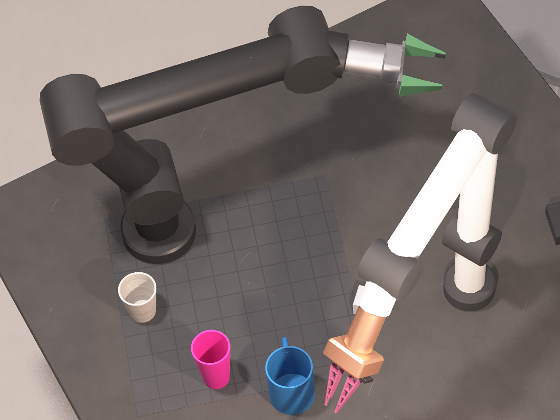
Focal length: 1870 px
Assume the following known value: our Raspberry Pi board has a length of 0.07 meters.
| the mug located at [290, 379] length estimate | 0.13 meters |
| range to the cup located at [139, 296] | 3.33 meters |
